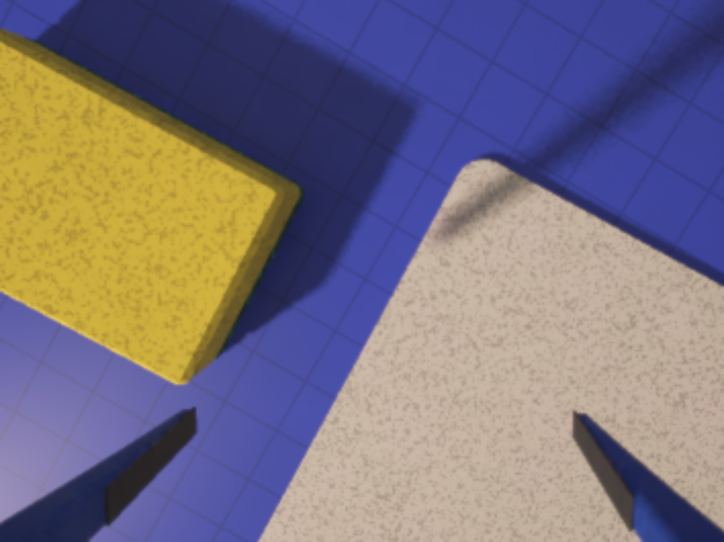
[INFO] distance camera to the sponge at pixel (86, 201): 5.9 inches
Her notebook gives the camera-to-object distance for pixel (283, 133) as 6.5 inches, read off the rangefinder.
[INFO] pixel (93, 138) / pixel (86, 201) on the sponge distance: 0.7 inches
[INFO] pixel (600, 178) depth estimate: 6 inches
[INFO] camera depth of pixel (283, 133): 6.5 inches
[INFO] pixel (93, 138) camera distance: 5.8 inches
